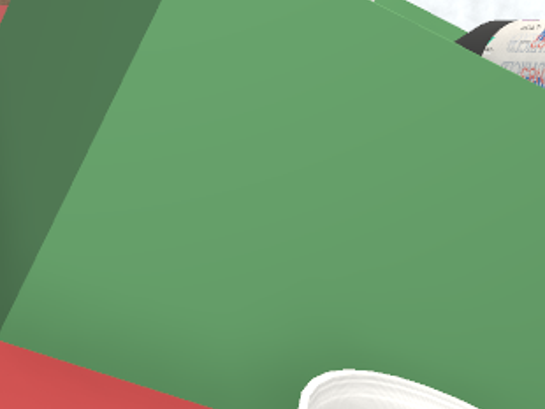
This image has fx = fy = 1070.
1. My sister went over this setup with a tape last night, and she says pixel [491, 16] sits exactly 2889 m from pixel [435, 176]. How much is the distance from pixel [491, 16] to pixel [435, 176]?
About 2889 millimeters, going by the photo. Is 2889 m a typo?
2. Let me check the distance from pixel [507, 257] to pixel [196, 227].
about 131 millimeters
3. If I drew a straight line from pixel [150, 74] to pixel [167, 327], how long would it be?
about 101 millimeters
